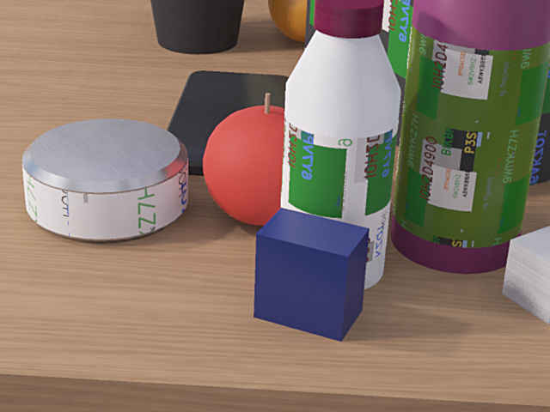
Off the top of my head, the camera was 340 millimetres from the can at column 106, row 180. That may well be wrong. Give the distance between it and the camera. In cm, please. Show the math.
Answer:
Real span ~ 8.2 cm
Edge pixels: (24, 181), (187, 181)
Apparent span = 187 - 24 = 163 px
Focal length ~ 1040 px
Depth = focal length * real span / apparent span = 1040 * 8.2 / 163 = 52.3 cm
